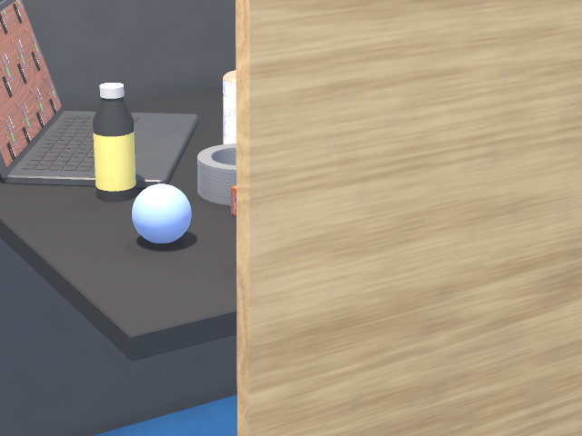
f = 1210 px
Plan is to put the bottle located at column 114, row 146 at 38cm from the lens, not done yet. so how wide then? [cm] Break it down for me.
Depth: about 152.1 cm
Edge pixels: (93, 143), (134, 141)
Apparent span = sqrt((134 - 93)^2 + (143 - 141)^2) = 41 px
Real span = depth * apparent span / focal length = 152.1 * 41 / 1210 = 5.2 cm
